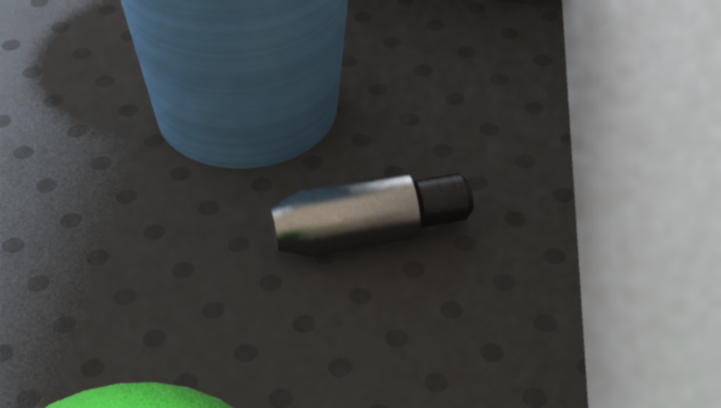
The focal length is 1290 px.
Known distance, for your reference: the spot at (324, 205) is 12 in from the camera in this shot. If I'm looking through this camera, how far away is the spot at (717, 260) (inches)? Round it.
6
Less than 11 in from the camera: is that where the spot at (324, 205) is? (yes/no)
no
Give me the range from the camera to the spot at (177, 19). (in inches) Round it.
12
